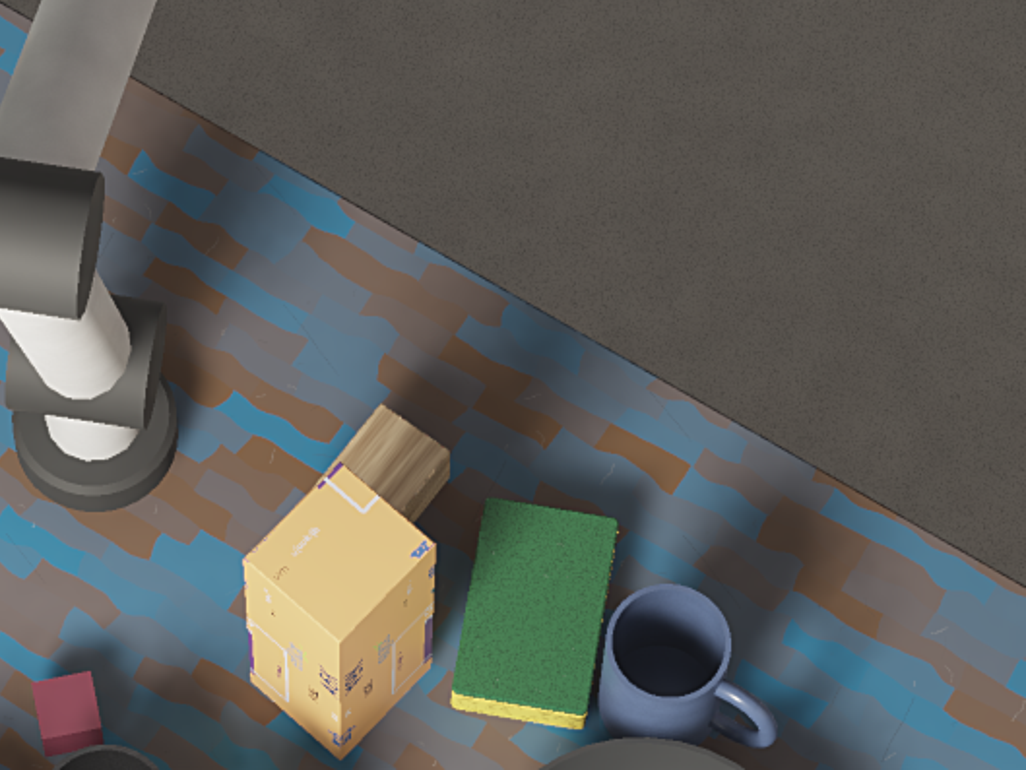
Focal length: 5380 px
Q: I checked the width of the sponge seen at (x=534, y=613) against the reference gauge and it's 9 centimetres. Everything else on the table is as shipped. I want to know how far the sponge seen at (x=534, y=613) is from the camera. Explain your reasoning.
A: True span ≈ 9.0 cm (given)
Opposite edges: (468, 602), (600, 624)
Span in the image = √((600 − 468)² + (624 − 602)²) = 134 px
Depth = focal length × true span / span in the image = 5380 × 9.0 / 134 = 361.3 cm
